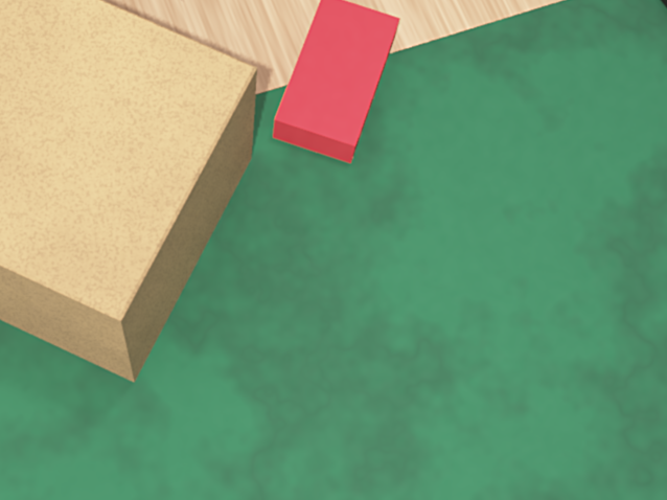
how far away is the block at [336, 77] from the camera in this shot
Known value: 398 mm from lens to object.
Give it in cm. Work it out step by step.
Distance from the camera ~ 39.8 cm, as given
So the depth is 39.8 cm.
